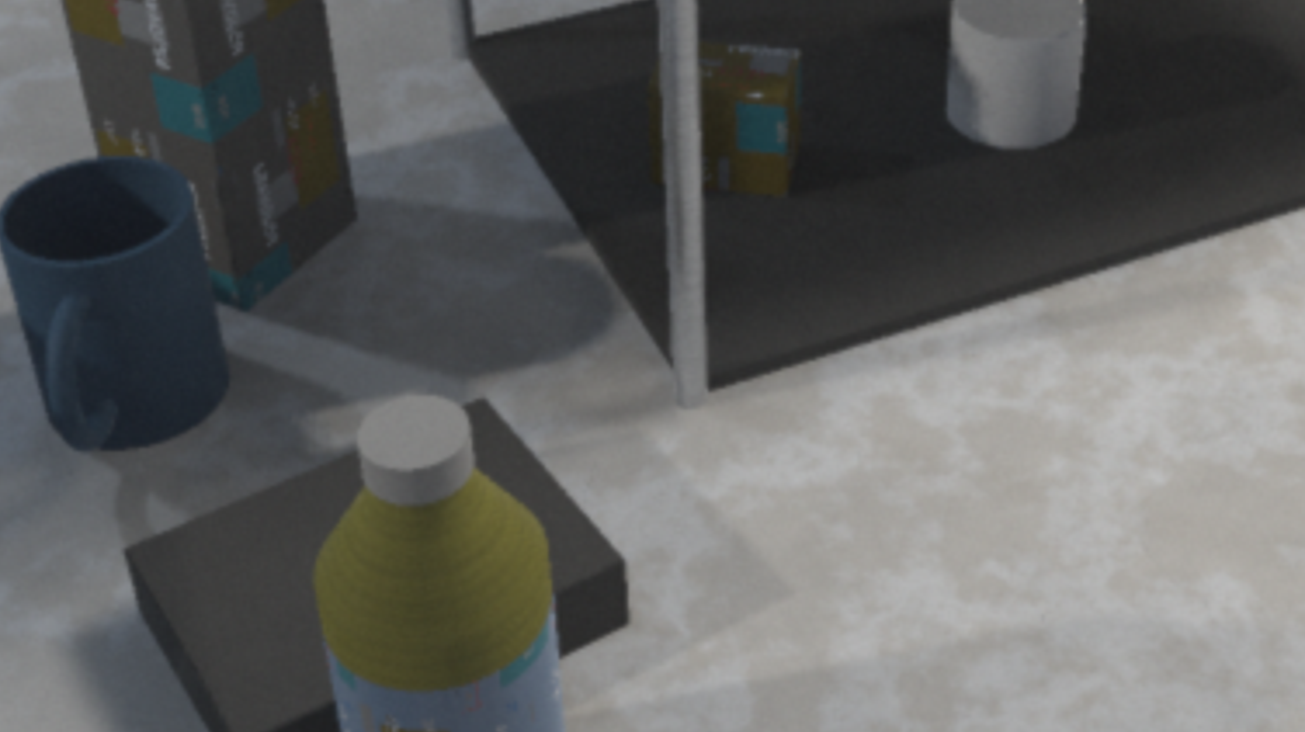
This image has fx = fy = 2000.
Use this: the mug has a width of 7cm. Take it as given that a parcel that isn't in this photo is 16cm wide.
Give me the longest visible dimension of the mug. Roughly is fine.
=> 12cm
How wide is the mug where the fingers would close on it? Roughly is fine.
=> 7cm
